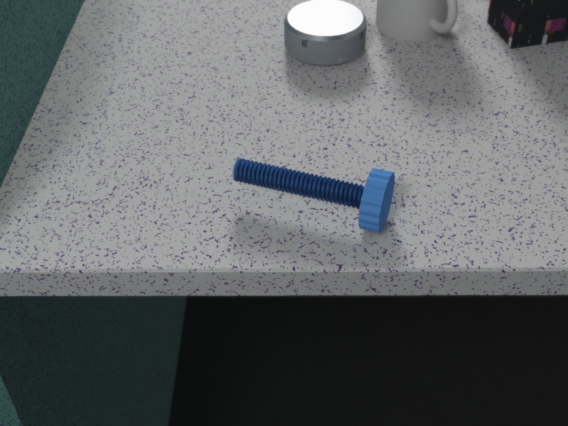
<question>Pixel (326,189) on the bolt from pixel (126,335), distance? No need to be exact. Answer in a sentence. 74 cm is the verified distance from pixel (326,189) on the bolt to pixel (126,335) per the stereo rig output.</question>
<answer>The segment joining pixel (326,189) on the bolt and pixel (126,335) has a length of 74 cm.</answer>
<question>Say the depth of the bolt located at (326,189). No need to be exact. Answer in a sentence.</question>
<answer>Along the camera's viewing axis, the bolt located at (326,189) is 72 cm out.</answer>
